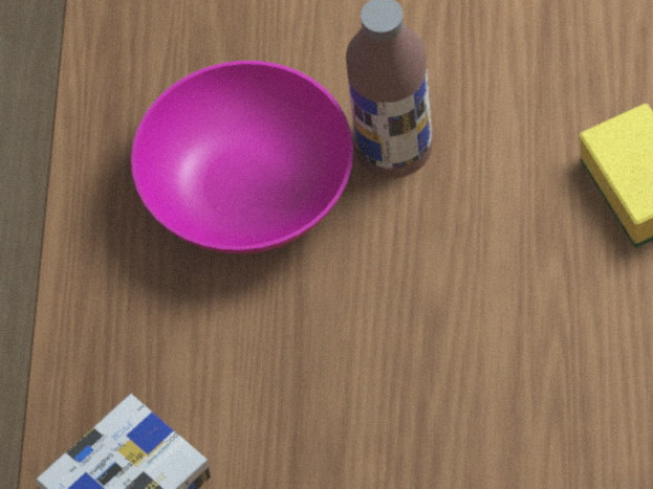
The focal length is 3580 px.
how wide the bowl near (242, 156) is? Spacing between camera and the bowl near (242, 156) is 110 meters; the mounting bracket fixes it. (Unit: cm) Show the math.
110 meters can't be right, so I'll go by the picture.
Depth ≈ 267.3 cm
Opposite edges: (131, 157), (352, 157)
Size in the image = 352 - 131 = 221 px
Physical size = depth × size in the image / focal length = 267.3 × 221 / 3580 = 16.5 cm
